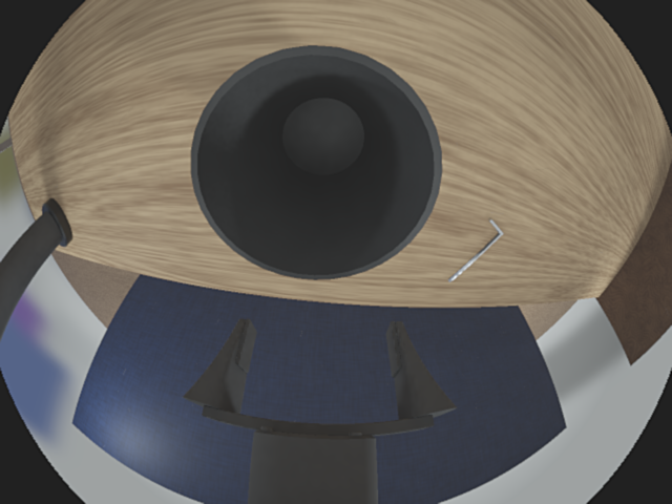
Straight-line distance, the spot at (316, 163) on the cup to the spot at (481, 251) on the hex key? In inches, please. 7.3
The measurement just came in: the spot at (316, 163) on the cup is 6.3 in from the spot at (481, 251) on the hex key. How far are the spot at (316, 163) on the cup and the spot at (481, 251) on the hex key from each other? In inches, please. 6.3
